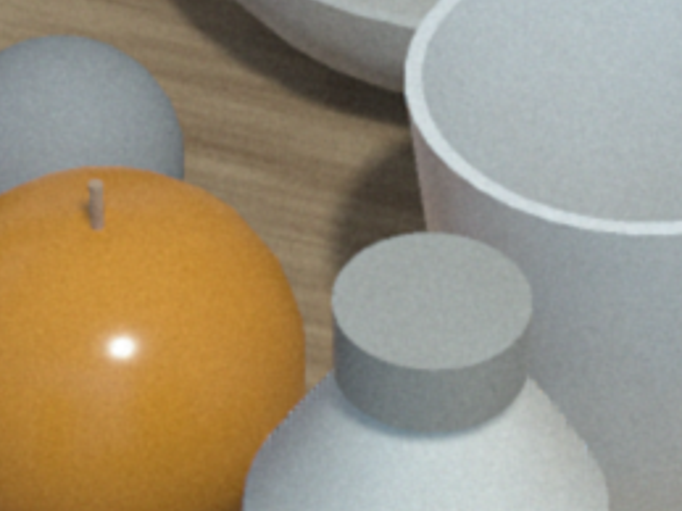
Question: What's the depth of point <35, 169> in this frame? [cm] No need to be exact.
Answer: 73

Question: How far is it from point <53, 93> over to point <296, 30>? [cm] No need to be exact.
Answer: 6

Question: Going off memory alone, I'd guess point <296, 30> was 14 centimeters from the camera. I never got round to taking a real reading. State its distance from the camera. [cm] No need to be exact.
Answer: 77

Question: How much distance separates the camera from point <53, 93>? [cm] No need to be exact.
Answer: 73

